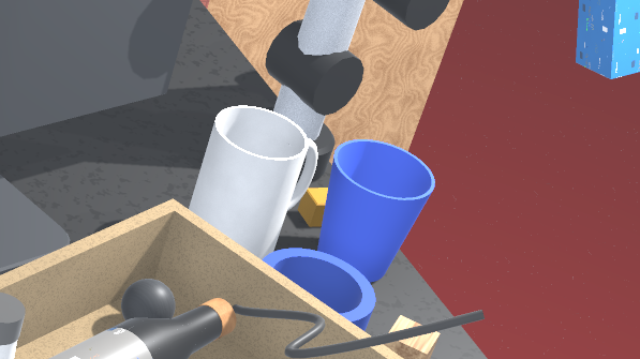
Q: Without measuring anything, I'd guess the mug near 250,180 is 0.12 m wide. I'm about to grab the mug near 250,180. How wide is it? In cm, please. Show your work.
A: Distance from the camera ≈ 174.2 cm
Edges: (205, 151), (297, 201)
Size in the image = √((297 − 205)² + (201 − 151)²) = 105 px
Focal length ≈ 2110 px
Real size = distance from the camera × size in the image / focal length = 174.2 × 105 / 2110 = 8.7 cm
